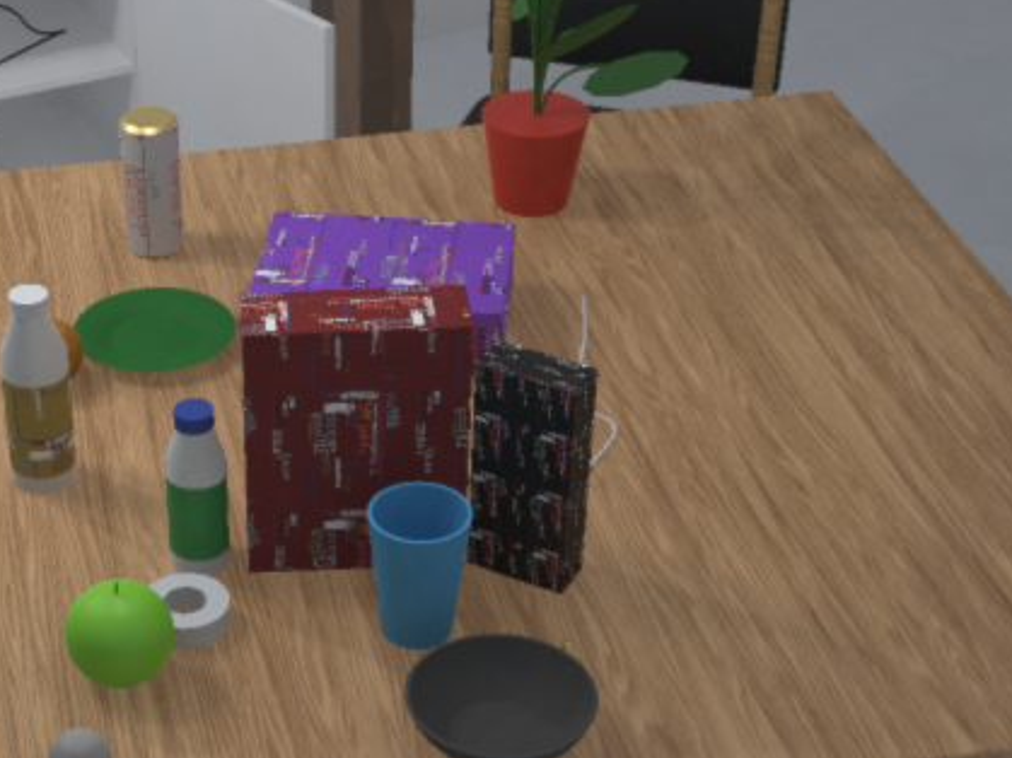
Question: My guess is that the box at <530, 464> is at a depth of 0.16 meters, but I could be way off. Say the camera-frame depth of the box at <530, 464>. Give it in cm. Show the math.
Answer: Actual size ≈ 8.5 cm
Opposite edges: (472, 462), (588, 471)
Size in pixels = √((588 − 472)² + (471 − 462)²) = 116 px
Focal length ≈ 2250 px
Depth = focal length × actual size ÷ size in pixels = 2250 × 8.5 ÷ 116 = 164.9 cm
